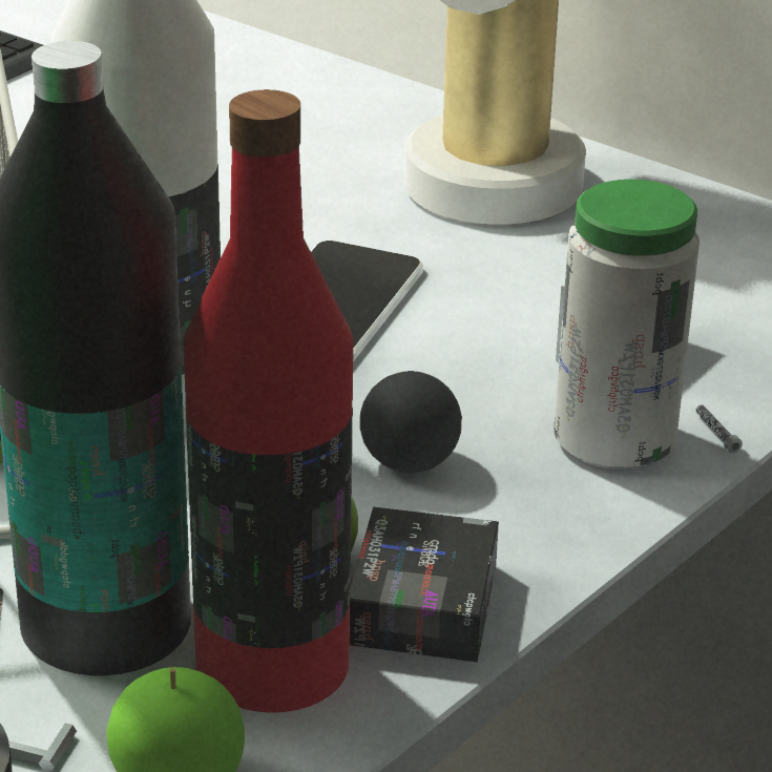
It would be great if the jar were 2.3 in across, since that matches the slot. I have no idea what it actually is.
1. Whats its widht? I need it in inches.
It measures about 2.7 in.
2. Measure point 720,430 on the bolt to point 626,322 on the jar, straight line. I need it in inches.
It comes to 4.6 in.
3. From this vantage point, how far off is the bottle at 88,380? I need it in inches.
Estimated at 35.6 in.
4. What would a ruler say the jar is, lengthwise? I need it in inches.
It measures roughly 6.3 in.
